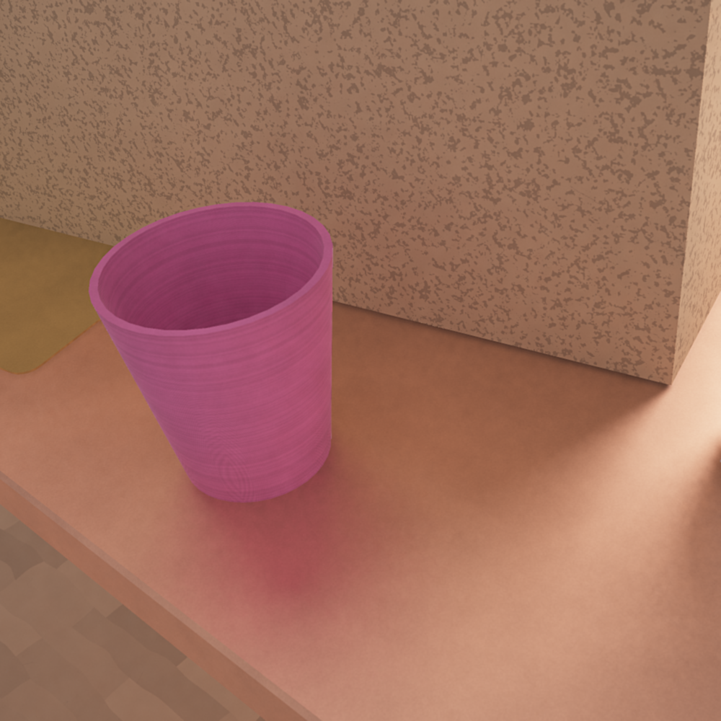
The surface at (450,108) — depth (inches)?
~14 in
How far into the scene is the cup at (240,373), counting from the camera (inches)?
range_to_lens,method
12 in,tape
12 in
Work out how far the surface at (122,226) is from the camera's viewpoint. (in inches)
~20 in
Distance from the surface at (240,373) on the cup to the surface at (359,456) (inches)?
~3 in
